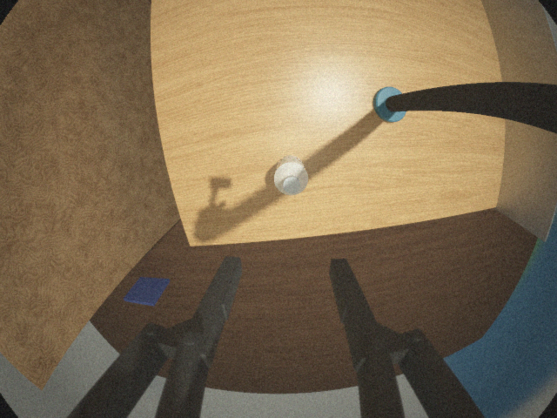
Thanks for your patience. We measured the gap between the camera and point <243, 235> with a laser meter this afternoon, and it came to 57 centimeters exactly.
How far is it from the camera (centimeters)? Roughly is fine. 57
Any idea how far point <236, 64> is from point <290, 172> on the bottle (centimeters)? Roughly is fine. 30
